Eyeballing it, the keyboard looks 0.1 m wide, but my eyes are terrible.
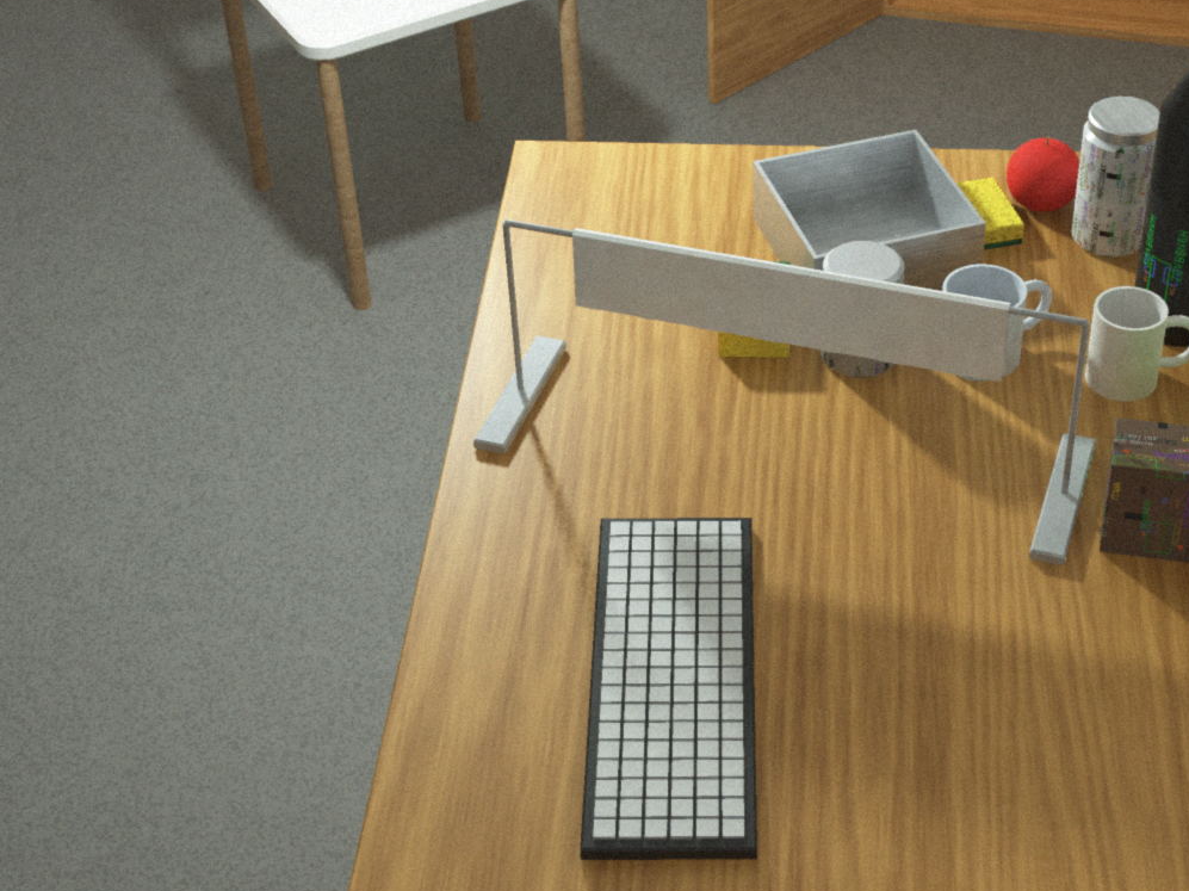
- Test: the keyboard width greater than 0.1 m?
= yes
